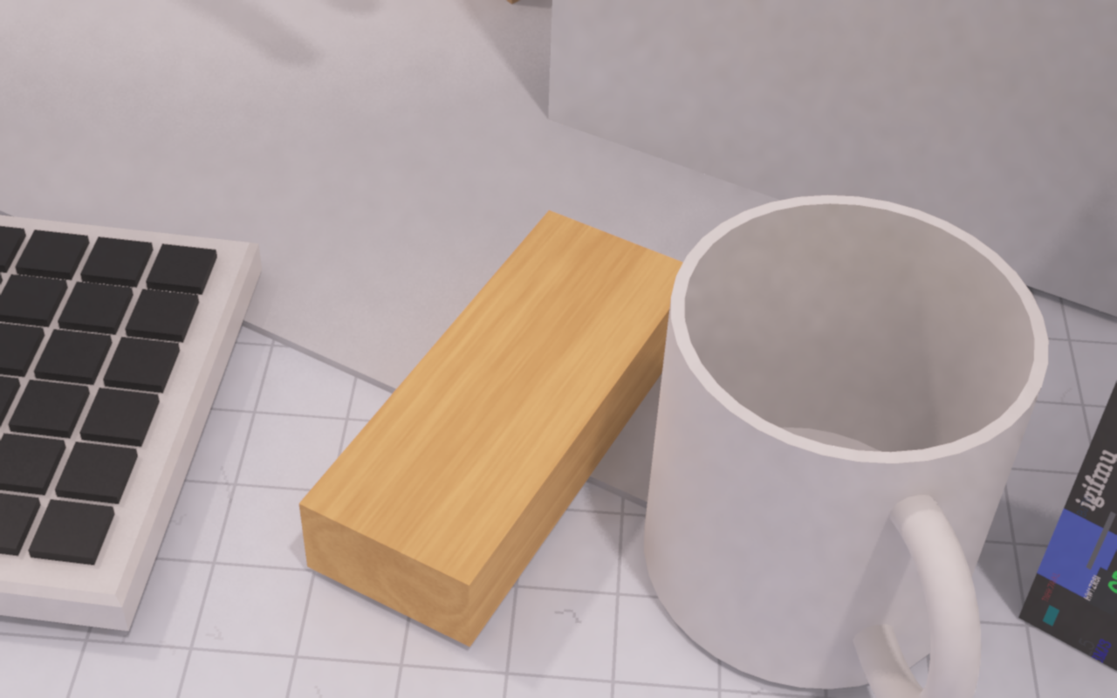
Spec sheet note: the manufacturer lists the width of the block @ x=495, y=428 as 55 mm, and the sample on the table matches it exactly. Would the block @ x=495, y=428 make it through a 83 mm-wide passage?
Yes.
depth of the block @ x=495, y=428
423 mm.
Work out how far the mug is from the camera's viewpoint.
437 mm.
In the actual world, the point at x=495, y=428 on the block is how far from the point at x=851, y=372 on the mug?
98 mm.
